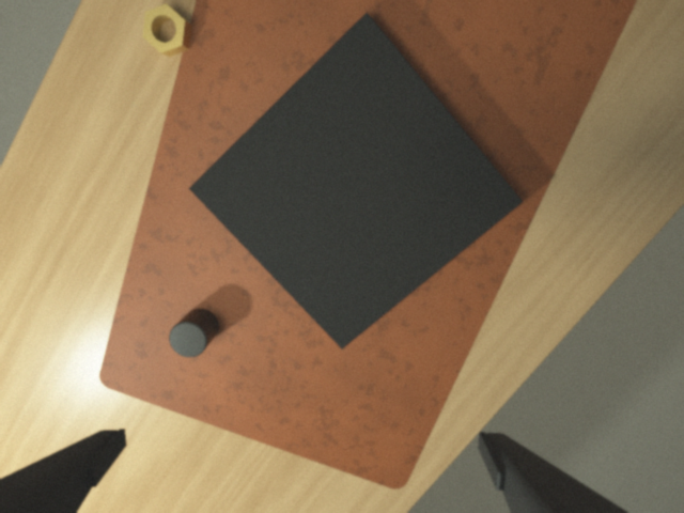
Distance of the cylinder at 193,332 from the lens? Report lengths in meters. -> Approximately 0.41 m.
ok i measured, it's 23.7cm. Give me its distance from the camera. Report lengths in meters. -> That's given as 0.237 m.
